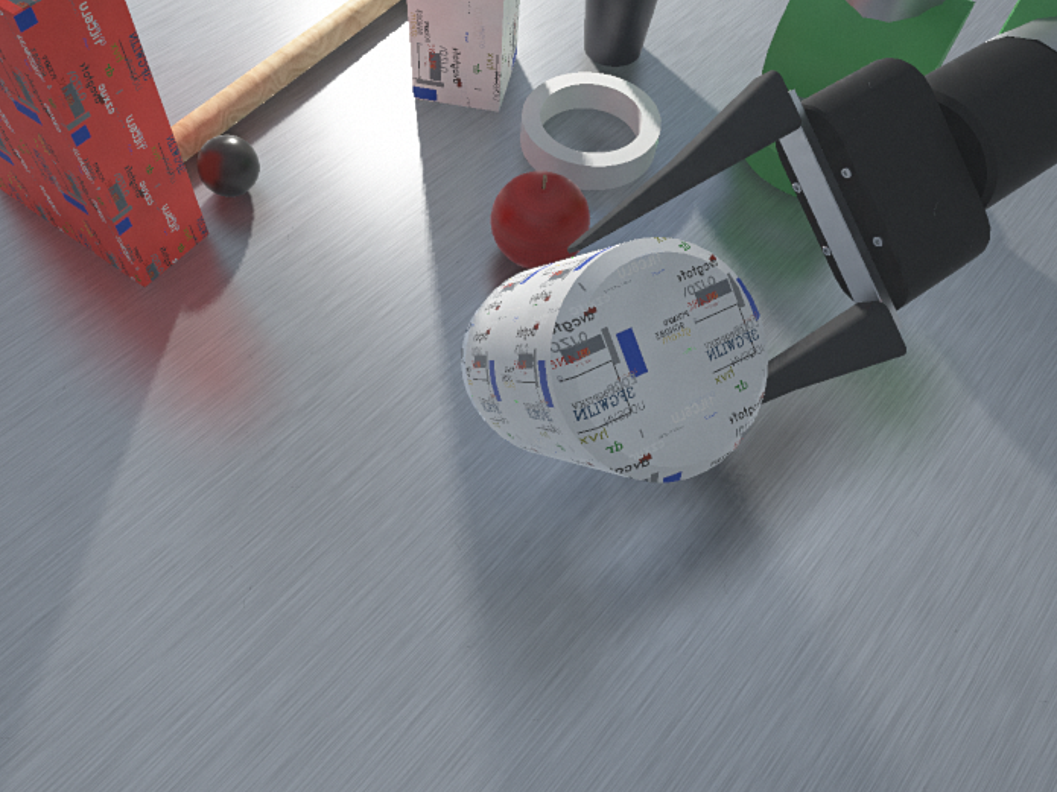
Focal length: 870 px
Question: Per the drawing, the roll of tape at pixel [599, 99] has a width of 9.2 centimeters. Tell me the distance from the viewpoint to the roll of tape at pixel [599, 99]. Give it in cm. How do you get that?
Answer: Physical size ≈ 9.2 cm, as given
Edges: (520, 131), (659, 131)
Apparent size = 659 - 520 = 139 px
Distance = focal length * physical size / apparent size = 870 * 9.2 / 139 = 57.6 cm
